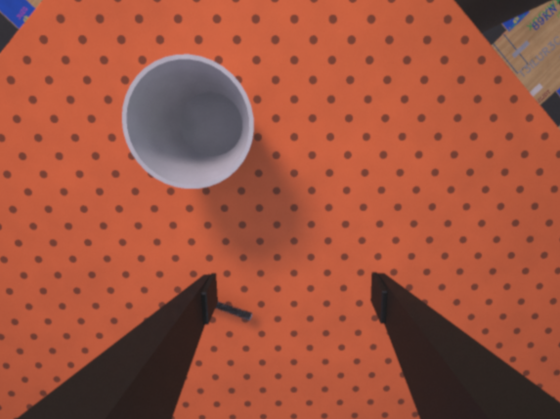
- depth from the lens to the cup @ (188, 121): 35.3cm
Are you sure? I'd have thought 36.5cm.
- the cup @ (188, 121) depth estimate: 35.3cm
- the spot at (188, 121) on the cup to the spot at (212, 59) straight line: 6cm
